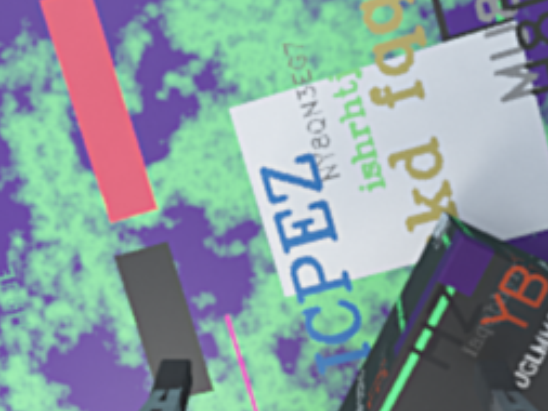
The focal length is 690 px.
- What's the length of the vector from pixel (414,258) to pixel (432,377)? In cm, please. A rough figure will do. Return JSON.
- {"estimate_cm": 5}
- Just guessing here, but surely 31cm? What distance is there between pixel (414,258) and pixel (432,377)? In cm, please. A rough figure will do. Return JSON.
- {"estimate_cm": 5}
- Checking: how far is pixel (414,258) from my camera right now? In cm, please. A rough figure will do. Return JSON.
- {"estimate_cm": 23}
